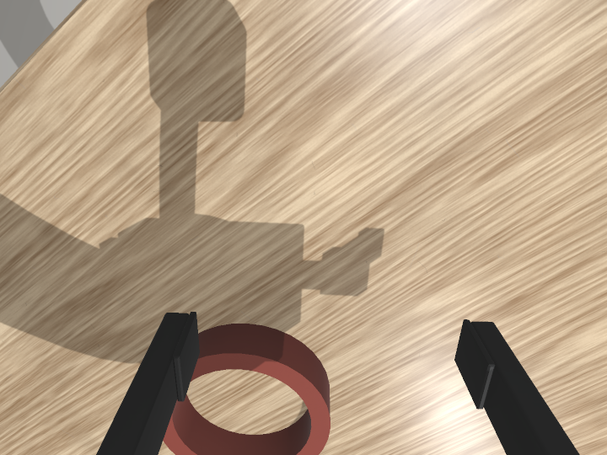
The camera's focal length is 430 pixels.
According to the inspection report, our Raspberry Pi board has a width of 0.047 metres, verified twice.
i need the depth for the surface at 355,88 It's roughly 0.183 metres from the lens.
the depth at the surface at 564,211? It's about 0.202 metres away.
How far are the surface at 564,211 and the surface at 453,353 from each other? Around 0.094 metres, point to point.
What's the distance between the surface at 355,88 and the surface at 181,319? They're about 0.119 metres apart.
